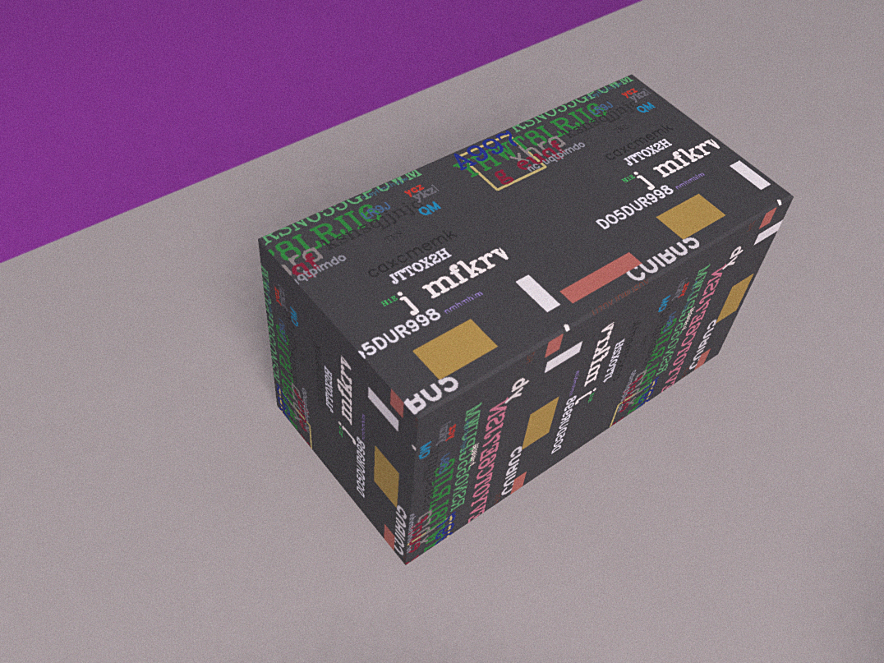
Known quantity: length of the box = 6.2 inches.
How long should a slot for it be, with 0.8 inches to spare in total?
7 inches
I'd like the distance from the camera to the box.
About 9.5 inches
